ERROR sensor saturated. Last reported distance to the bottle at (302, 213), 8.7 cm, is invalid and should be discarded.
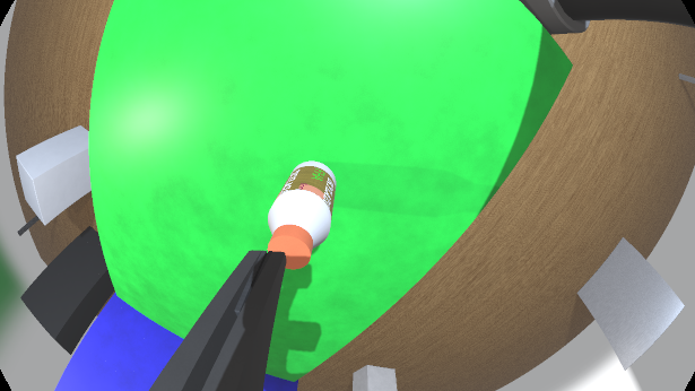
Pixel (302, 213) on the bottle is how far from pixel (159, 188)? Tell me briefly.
About 24.6 cm.
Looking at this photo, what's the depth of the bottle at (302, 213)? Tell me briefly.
Depth: 16.8 cm.
